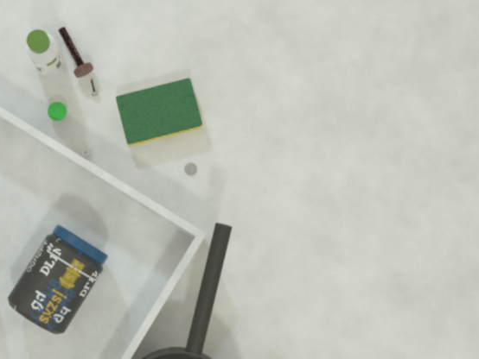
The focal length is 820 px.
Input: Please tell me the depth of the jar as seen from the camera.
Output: 105.7 centimeters.
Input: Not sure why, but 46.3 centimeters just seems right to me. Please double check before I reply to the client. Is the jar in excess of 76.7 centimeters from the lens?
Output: Yes.
